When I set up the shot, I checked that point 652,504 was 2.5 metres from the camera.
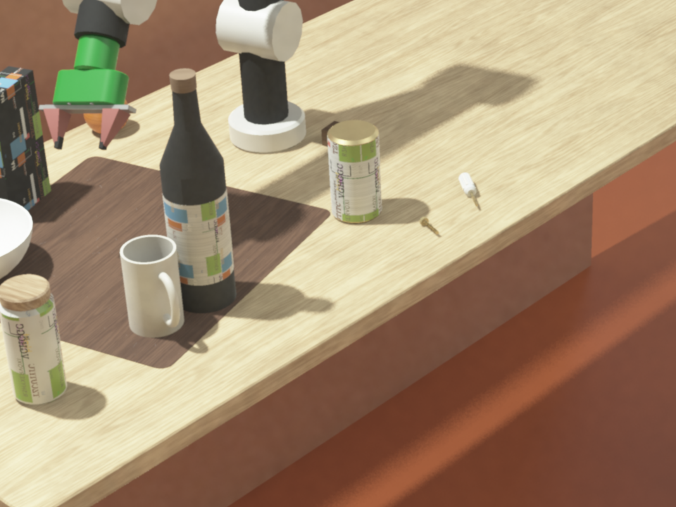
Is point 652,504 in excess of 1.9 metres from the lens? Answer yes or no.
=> yes
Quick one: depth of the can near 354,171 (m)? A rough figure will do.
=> ~1.7 metres
